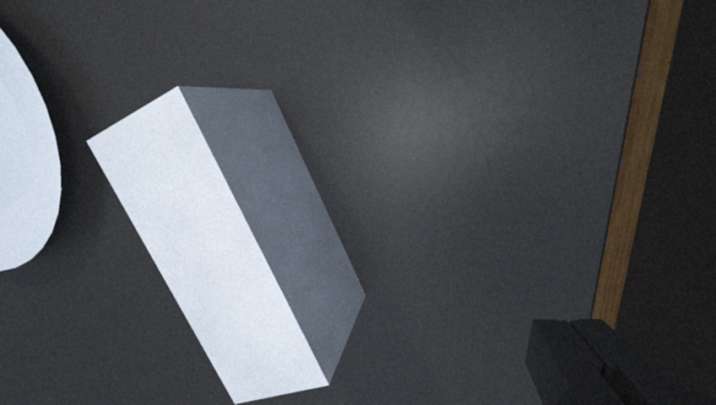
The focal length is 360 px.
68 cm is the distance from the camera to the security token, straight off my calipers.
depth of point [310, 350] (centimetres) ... 16
